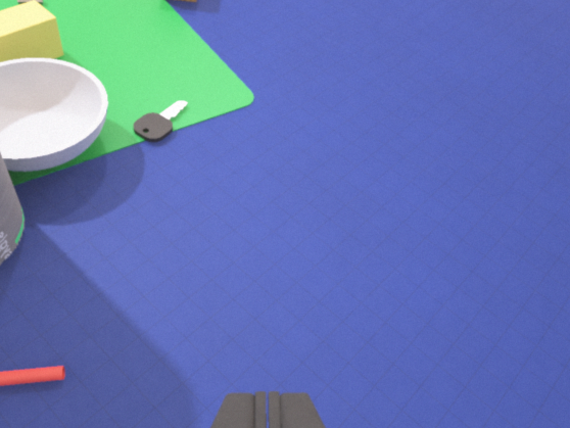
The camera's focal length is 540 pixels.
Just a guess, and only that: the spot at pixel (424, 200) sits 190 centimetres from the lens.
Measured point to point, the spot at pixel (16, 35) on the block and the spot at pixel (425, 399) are 32 centimetres apart.
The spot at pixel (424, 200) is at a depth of 33 centimetres.
